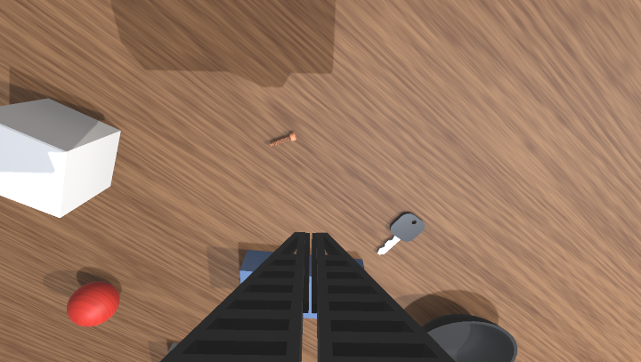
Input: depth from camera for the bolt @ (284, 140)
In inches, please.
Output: That's 8.1 in.
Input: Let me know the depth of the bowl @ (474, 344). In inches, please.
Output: Somewhere near 11.5 in.
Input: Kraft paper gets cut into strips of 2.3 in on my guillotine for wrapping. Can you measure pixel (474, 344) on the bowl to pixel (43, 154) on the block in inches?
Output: Roughly 15.6 in.
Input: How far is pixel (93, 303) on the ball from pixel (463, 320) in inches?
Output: 12.9 in or so.
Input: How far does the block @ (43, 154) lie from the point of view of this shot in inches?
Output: Looks like 6.3 in.
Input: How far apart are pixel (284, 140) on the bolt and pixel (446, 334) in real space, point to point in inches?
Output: They're about 10.2 in apart.
